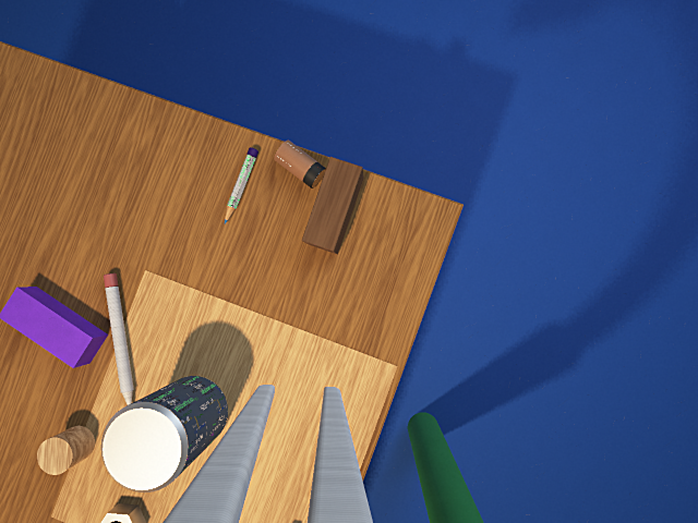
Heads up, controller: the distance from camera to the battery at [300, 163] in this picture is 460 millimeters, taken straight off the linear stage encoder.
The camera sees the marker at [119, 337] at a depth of 476 millimeters.
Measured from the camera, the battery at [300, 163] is 460 millimeters away.
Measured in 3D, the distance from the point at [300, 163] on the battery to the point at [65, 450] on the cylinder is 377 millimeters.
